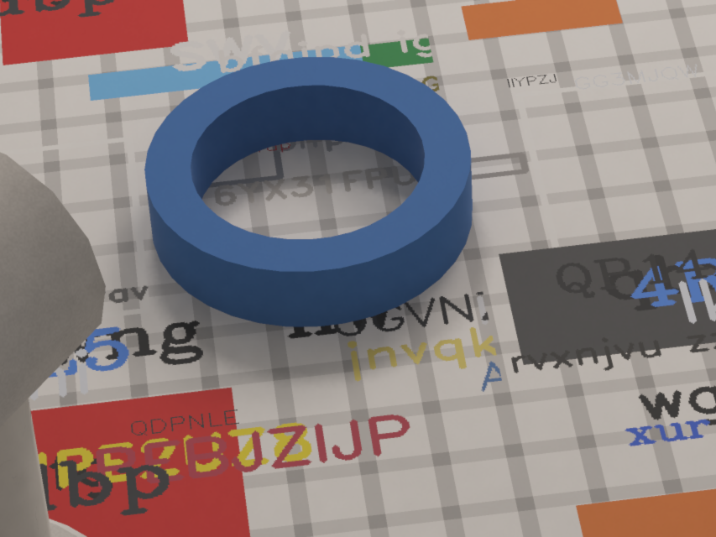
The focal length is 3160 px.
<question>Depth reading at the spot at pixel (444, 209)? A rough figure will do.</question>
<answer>39 inches.</answer>
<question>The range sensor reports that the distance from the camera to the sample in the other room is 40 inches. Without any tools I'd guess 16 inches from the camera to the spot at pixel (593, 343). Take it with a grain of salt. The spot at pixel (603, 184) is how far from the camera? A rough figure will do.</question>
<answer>41 inches.</answer>
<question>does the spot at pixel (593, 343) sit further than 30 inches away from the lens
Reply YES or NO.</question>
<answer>YES.</answer>
